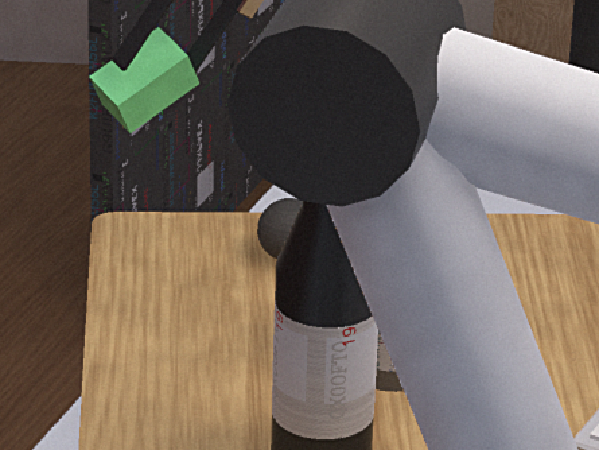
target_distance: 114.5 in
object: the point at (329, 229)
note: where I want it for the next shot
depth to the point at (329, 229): 57.7 in.
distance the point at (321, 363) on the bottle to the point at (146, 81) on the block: 12.5 in.
